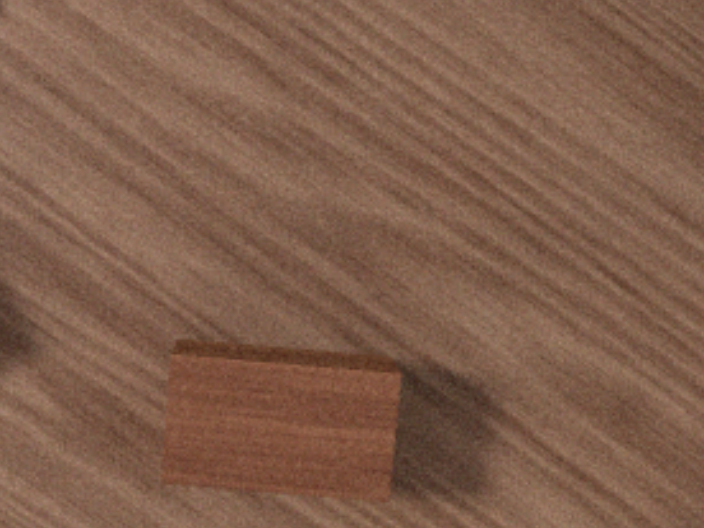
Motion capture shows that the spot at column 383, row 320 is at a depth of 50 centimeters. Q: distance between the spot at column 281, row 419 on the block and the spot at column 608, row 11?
20.3 centimeters

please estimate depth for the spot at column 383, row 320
50 centimeters

